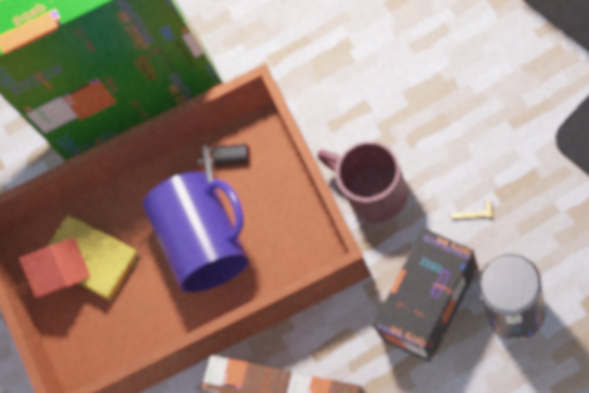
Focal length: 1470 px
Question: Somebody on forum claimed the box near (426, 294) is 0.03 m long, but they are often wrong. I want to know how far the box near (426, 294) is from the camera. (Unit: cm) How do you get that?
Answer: True span ≈ 12.9 cm
Edges: (400, 347), (453, 240)
Span in the image = √((453 − 400)² + (347 − 240)²) = 119 px
Depth = focal length × true span / span in the image = 1470 × 12.9 / 119 = 159.4 cm
